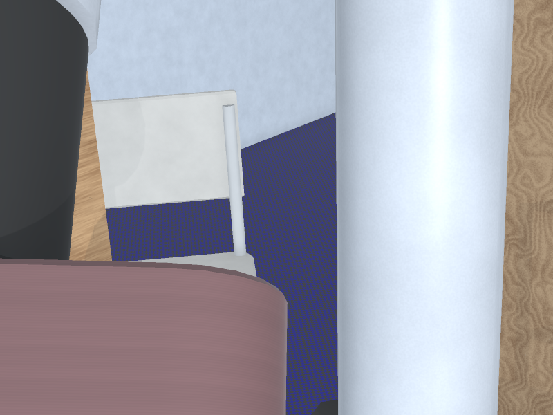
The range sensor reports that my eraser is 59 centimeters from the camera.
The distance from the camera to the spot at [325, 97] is 516.9 centimeters.
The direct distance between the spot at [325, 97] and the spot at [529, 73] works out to 370.3 centimeters.
